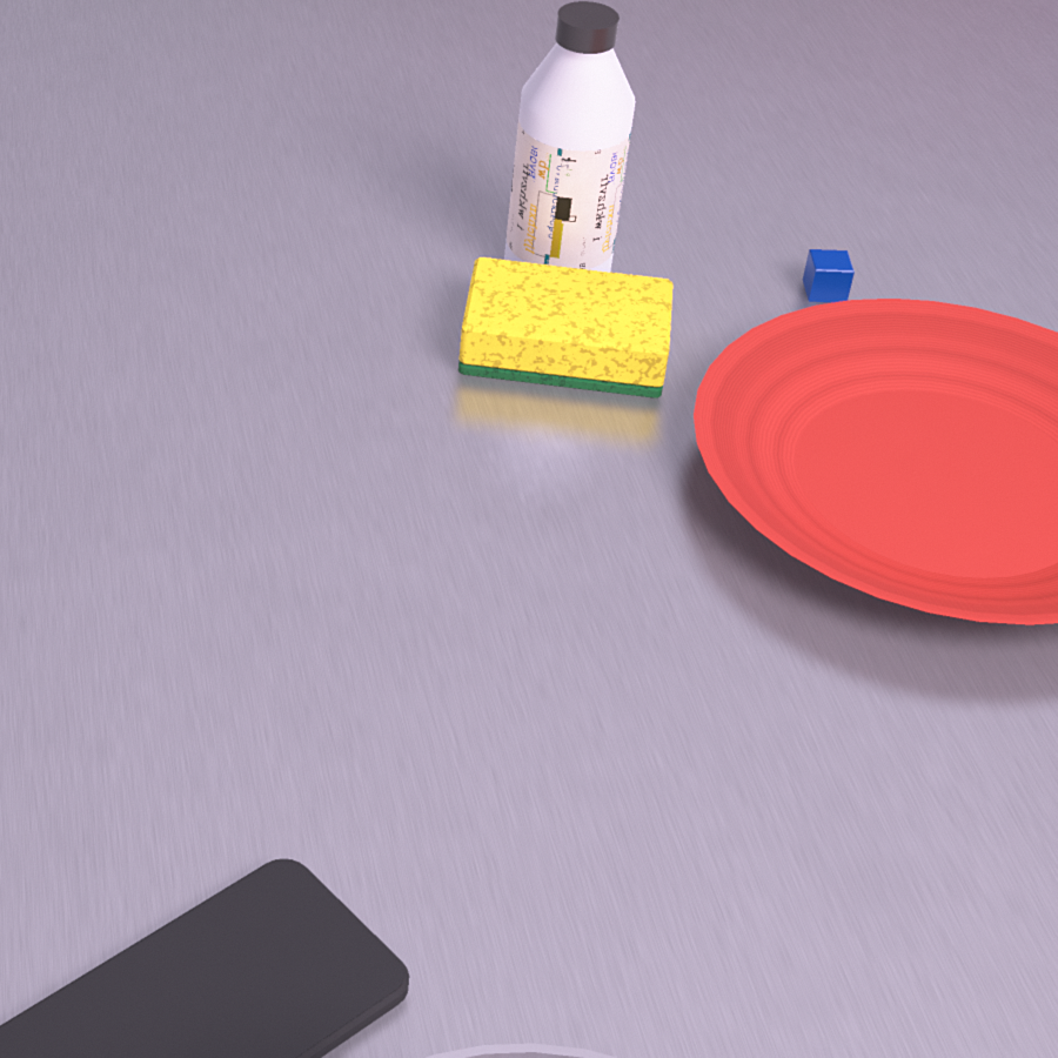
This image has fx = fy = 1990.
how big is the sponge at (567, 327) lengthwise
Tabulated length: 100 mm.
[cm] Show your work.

Actual span = 10.0 cm (your figure)
No estimate is needed, so the answer is 10.0 cm.
